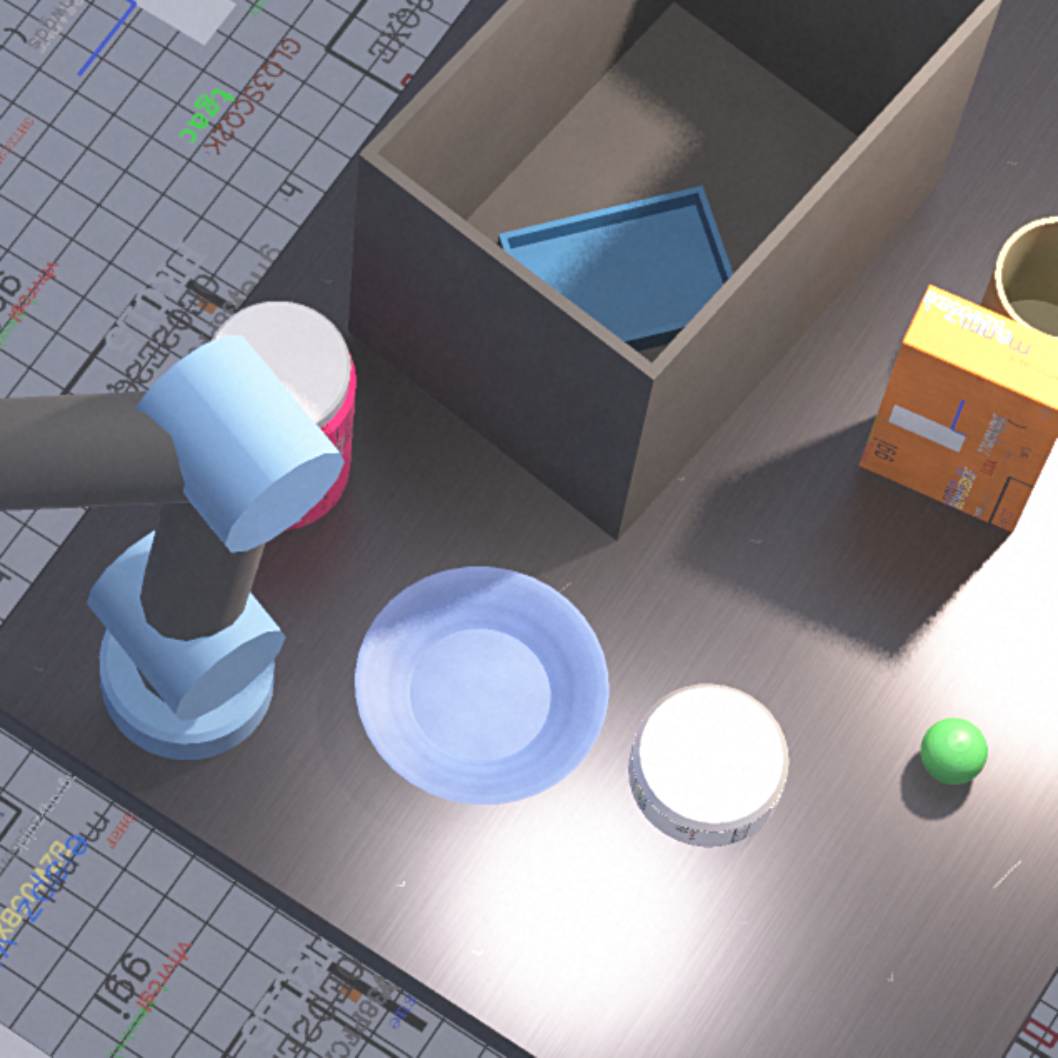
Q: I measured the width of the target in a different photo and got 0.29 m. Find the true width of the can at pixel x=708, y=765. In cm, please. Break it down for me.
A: Distance ~ 223.7 cm
Edges: (628, 765), (787, 765)
Span in pixels = 787 - 628 = 159 px
Focal length ~ 4120 px
Actual span = distance * span in pixels / focal length = 223.7 * 159 / 4120 = 8.6 cm
